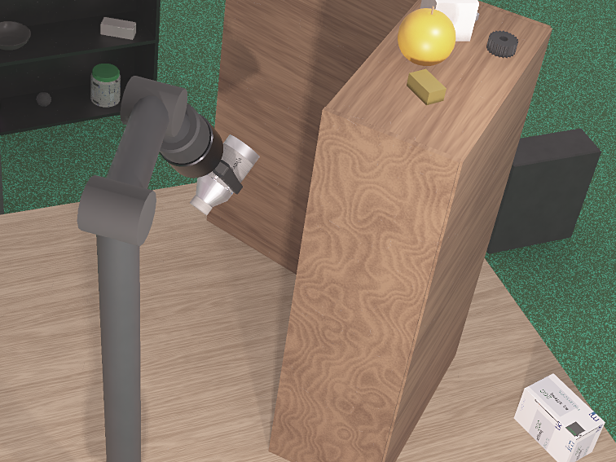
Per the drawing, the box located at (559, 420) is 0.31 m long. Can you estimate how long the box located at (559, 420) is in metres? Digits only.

0.31

